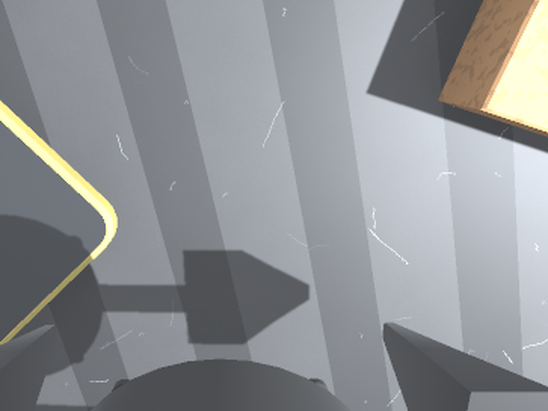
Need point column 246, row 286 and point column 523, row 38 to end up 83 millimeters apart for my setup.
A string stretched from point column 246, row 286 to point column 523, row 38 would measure 105 millimeters.
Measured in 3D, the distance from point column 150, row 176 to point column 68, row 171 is 26 millimeters.
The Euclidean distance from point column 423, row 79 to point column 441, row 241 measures 53 millimeters.
